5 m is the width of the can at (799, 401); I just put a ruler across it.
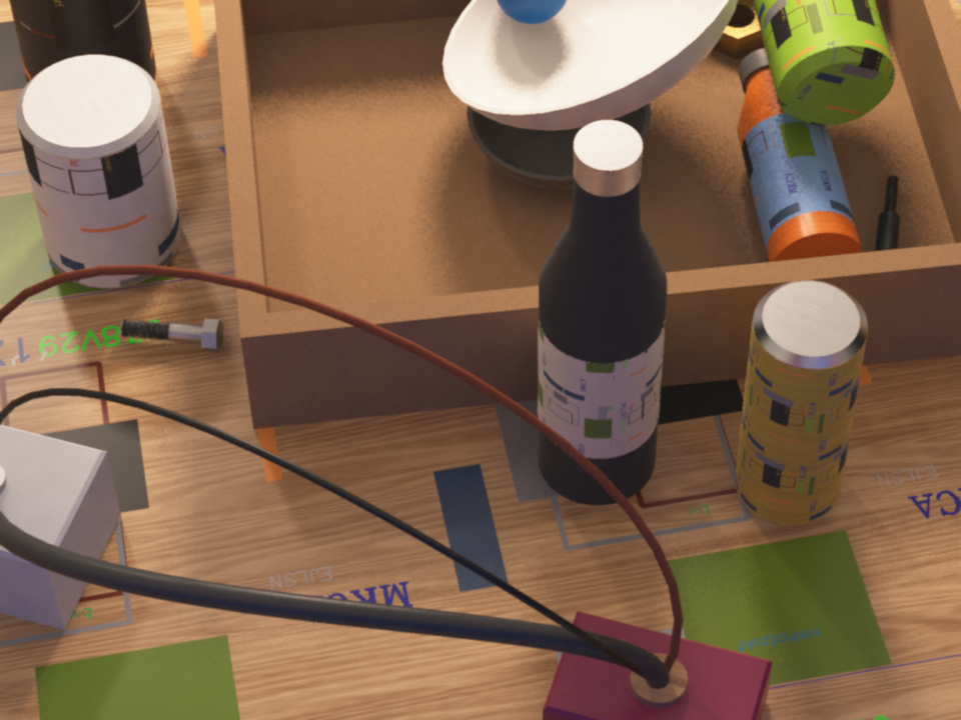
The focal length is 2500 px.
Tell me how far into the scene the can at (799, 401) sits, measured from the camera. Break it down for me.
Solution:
5 m can't be right, so I'll go by the picture.
Physical size: about 5.1 cm
Opposite edges: (745, 394), (853, 412)
Apparent size = sqrt((853 - 745)^2 + (412 - 394)^2) = 109 px
Depth = focal length * physical size / apparent size = 2500 * 5.1 / 109 = 117.0 cm
